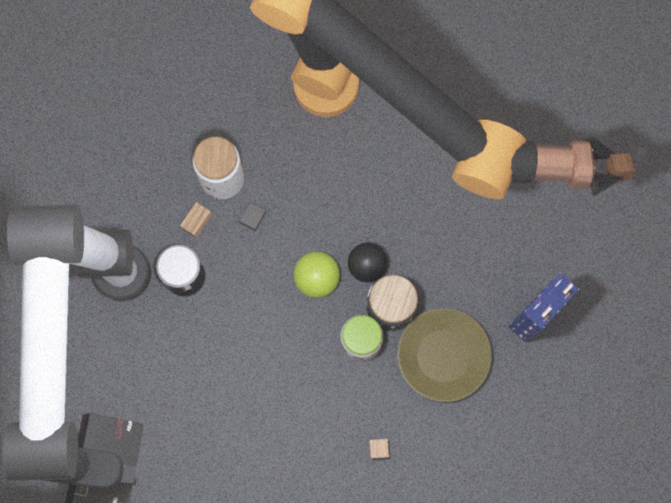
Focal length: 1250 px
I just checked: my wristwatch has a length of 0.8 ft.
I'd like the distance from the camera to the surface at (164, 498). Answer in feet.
7.1 ft
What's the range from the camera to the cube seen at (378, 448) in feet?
7.1 ft
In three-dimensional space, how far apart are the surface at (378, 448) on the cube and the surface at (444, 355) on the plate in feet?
0.7 ft
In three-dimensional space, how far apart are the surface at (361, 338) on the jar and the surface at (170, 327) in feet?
1.2 ft
